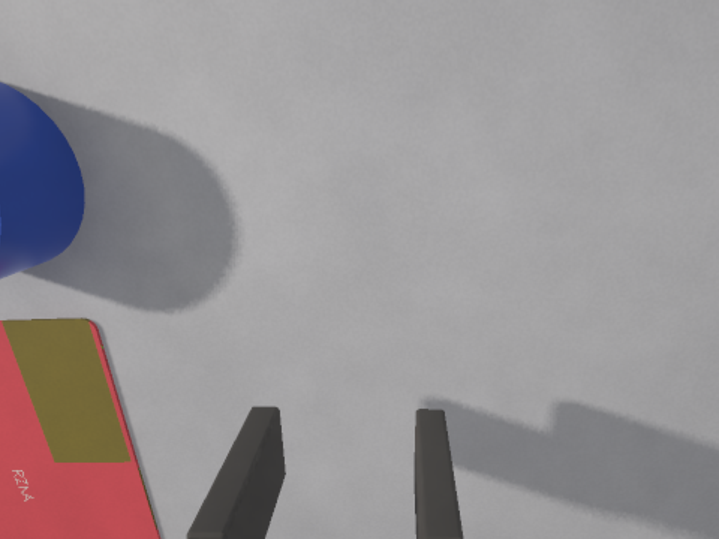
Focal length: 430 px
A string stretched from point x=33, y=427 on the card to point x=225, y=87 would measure 10.7cm.
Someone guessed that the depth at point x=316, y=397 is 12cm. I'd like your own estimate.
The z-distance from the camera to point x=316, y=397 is 11.3cm.
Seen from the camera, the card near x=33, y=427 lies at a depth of 12.6cm.
